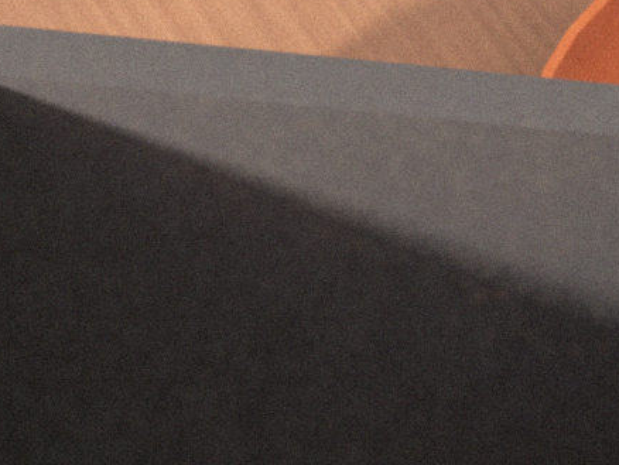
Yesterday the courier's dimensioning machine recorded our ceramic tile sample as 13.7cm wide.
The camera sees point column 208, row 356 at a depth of 71.4cm.
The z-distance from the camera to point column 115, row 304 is 69.8cm.
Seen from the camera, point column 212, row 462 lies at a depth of 75.6cm.
